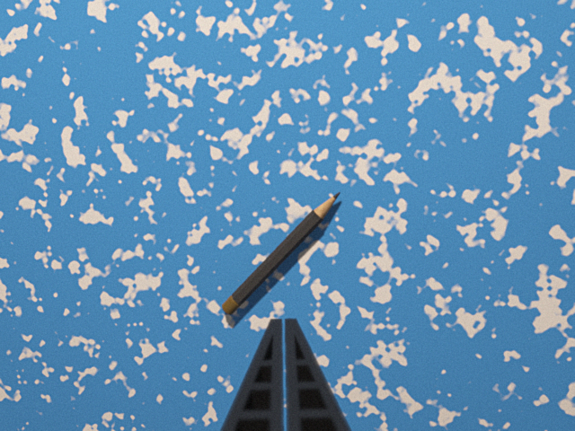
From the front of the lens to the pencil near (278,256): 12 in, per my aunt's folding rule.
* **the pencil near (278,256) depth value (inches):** 12
